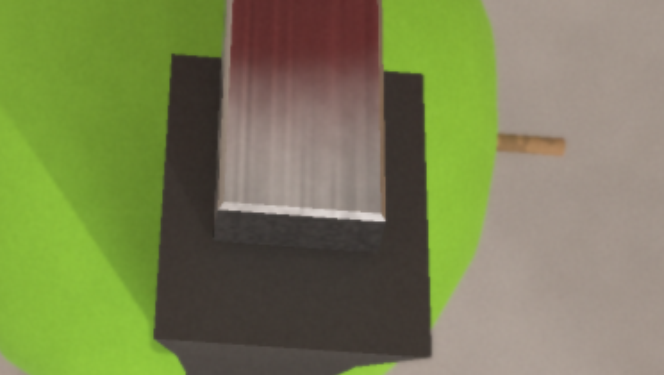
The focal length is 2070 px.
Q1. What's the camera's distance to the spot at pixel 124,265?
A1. Approx. 24 centimeters.

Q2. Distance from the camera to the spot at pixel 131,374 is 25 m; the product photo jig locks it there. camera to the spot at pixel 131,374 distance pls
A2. I think there's been a mix-up: it looks like 25 centimeters, not 25 m.

